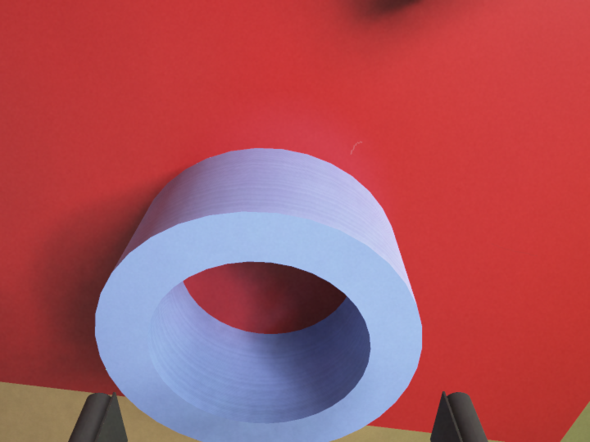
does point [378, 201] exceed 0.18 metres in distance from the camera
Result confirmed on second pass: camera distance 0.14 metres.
no

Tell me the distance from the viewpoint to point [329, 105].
It's 0.13 metres away.

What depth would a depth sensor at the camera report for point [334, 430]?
That's 0.14 metres.

